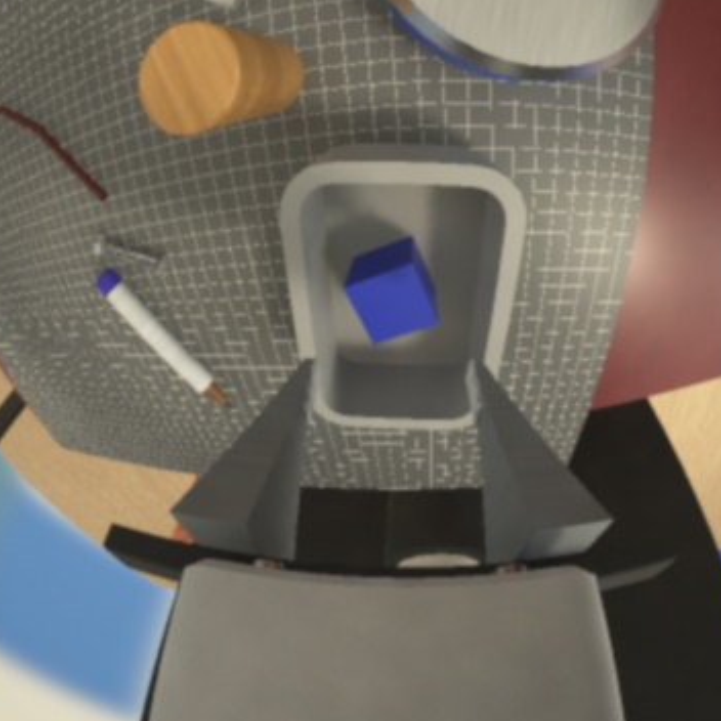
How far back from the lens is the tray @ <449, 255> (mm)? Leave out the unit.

142

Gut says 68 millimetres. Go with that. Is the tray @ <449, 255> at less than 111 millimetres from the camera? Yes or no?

no

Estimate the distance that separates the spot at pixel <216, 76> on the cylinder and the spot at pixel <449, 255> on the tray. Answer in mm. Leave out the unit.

103

